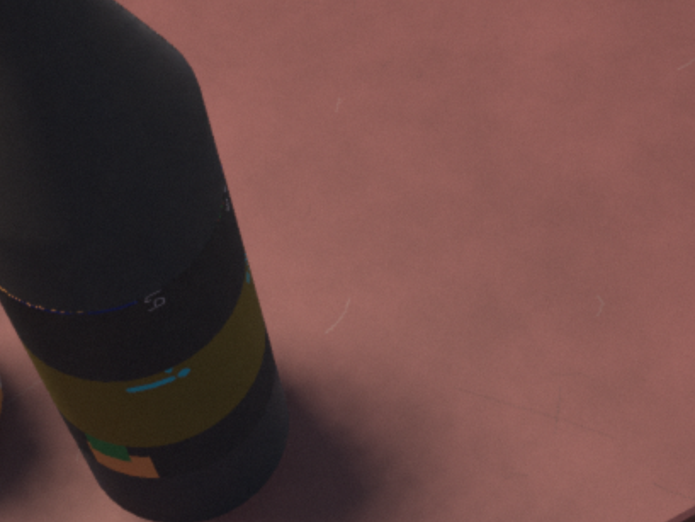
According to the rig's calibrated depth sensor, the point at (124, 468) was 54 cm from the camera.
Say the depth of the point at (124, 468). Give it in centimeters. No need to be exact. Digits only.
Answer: 54
